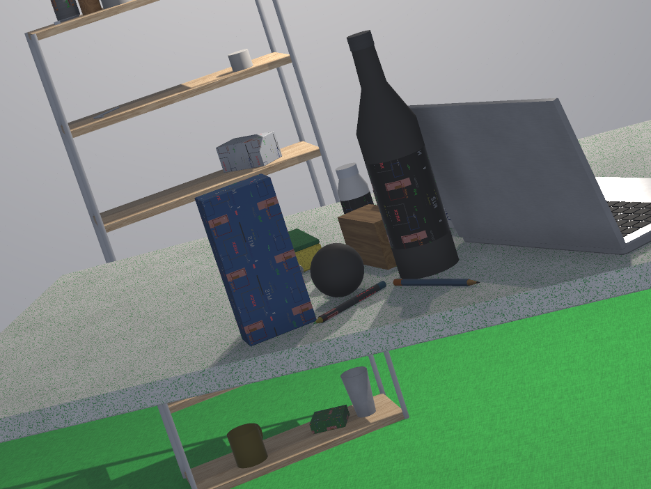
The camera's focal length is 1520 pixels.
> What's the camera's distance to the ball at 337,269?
1.84 meters
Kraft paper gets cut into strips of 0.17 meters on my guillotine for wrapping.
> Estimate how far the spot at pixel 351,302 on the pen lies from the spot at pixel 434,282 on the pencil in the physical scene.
0.1 meters
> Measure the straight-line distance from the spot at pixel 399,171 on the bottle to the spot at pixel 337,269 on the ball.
0.14 meters
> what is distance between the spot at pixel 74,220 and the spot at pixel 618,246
3.69 meters
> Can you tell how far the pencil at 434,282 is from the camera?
1.79 meters
